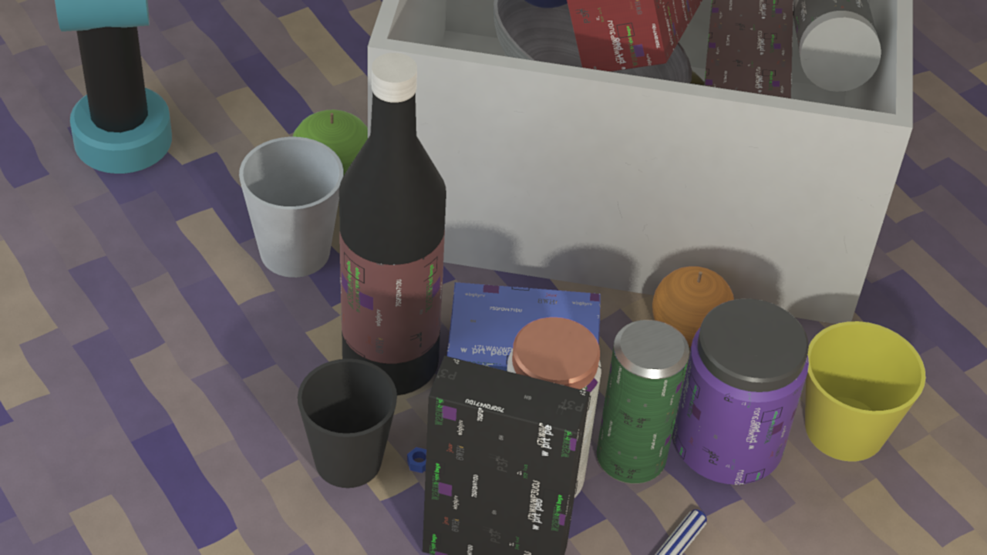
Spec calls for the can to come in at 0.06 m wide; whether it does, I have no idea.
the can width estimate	0.05 m
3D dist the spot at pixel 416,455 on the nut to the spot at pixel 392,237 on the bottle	0.18 m
